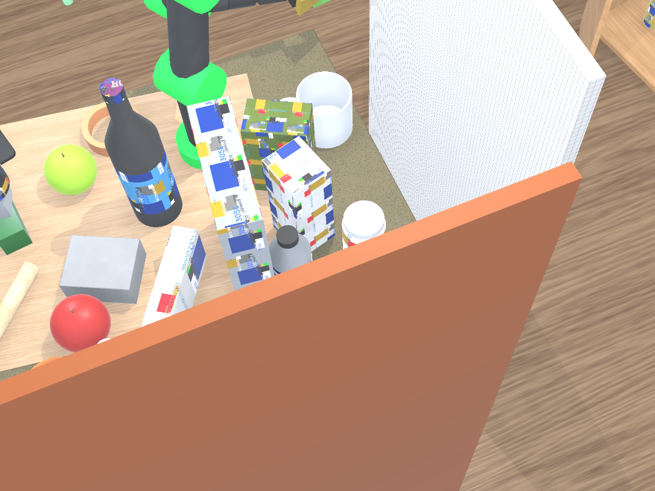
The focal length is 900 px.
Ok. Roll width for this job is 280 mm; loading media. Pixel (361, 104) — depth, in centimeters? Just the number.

244.2

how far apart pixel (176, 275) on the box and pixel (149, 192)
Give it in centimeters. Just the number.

14

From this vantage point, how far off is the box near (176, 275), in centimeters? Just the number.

127.4

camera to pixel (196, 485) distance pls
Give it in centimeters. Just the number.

114.6

